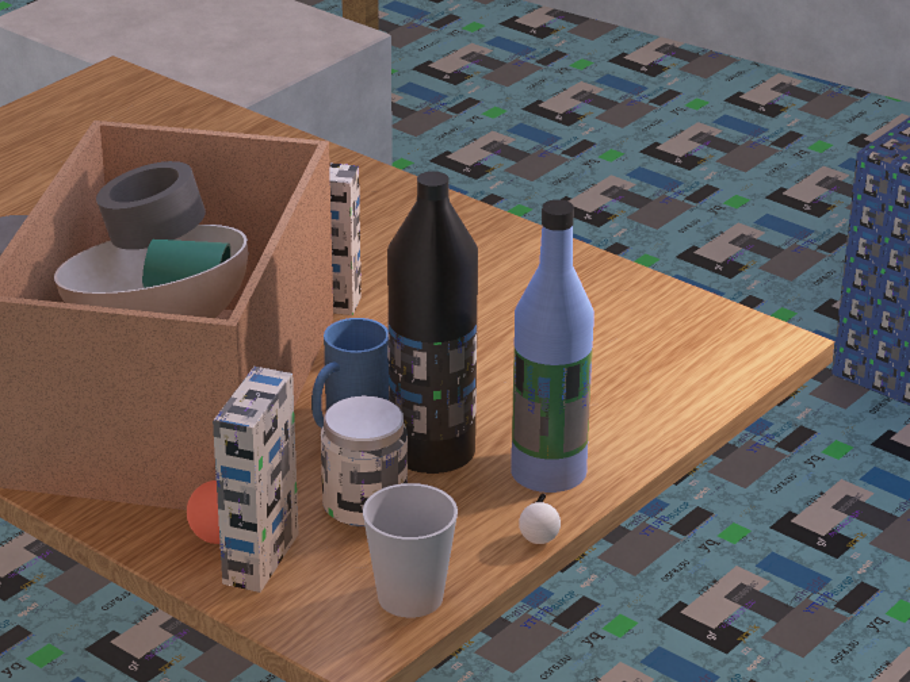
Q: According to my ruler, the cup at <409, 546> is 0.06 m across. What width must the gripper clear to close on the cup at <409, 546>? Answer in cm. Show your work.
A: Physical span = 6.0 cm (as stated)
No estimate is needed, so the answer is 6.0 cm.
